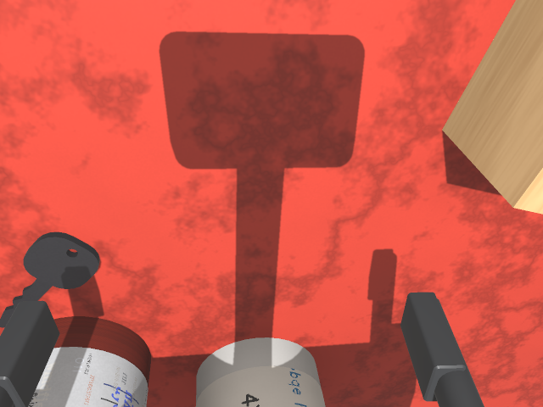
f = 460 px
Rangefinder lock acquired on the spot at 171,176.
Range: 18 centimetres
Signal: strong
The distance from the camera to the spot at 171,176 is 18 centimetres.
